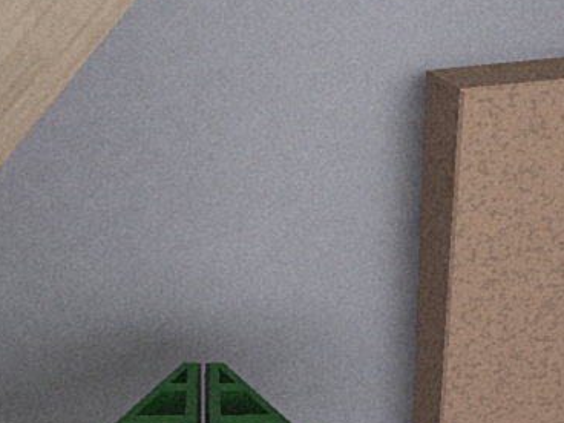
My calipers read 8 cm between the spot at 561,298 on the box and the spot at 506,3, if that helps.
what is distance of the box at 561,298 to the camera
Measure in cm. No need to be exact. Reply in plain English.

Relative to the camera, the box at 561,298 sits at a depth of 16 cm.

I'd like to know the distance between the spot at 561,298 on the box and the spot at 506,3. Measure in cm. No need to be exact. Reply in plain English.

Taking depth into account, the spot at 561,298 on the box and the spot at 506,3 are 8 cm apart.

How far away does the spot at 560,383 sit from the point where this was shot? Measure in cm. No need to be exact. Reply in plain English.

The camera sees the spot at 560,383 at a depth of 17 cm.

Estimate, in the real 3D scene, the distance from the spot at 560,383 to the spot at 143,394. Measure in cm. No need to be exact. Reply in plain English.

A straight line from the spot at 560,383 to the spot at 143,394 would be 13 cm long.

